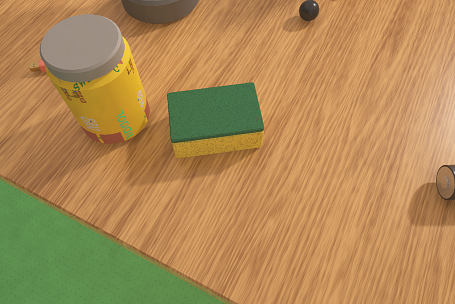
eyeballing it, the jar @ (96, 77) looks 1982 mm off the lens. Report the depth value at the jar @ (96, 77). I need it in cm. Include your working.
Real size: about 7.2 cm
Edges: (63, 98), (133, 57)
Size in the image = sqrt((133 - 63)^2 + (98 - 57)^2) = 81 px
Focal length: about 370 px
Distance = focal length * real size / size in the image = 370 * 7.2 / 81 = 32.9 cm
